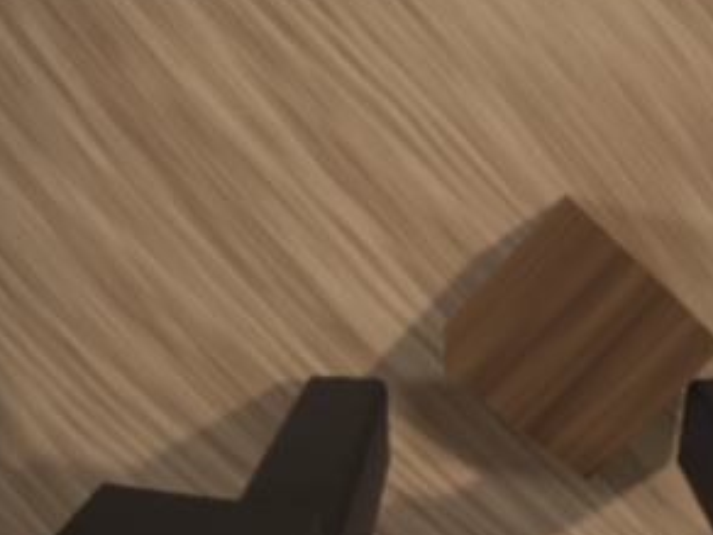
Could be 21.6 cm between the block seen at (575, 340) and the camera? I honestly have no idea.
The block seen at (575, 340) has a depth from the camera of 8.9 cm.
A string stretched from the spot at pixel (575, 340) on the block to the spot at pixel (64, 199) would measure 8.6 cm.
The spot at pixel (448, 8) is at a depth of 9.5 cm.
